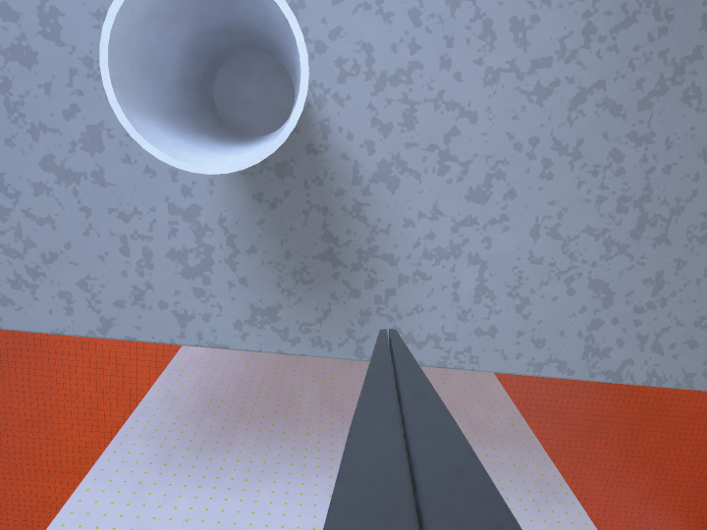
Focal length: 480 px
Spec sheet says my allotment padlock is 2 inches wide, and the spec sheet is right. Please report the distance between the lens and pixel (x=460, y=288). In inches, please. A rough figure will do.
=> 13 inches
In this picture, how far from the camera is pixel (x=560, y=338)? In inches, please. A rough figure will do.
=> 13 inches
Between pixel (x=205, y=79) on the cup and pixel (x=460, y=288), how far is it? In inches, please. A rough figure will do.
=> 8 inches
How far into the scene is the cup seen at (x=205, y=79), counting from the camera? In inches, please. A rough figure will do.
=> 11 inches
